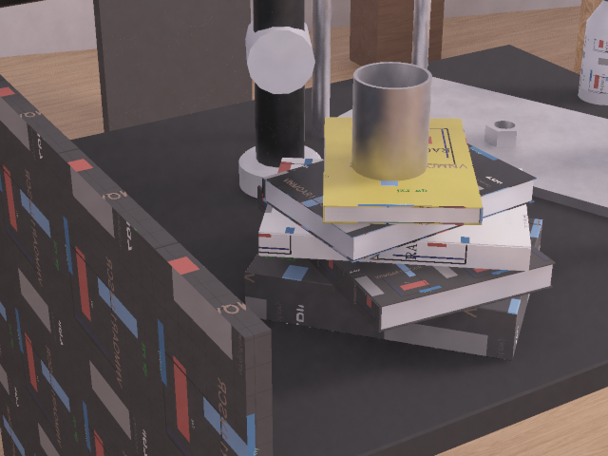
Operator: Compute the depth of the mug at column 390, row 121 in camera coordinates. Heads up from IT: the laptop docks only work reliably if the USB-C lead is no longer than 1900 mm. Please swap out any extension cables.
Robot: 983 mm
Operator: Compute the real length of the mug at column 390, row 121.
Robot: 106 mm
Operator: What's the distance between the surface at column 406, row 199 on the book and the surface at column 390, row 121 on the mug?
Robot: 66 mm
